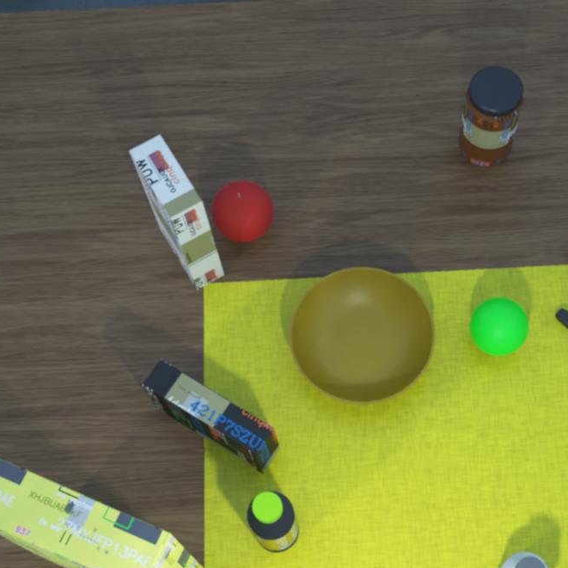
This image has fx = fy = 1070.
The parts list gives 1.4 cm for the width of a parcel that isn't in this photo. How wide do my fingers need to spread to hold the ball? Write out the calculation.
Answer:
Depth ≈ 123.8 cm
Opposite edges: (470, 326), (528, 326)
Size in pixels = 528 - 470 = 58 px
Actual size = depth · size in pixels / focal length = 123.8 · 58 / 1070 = 6.7 cm
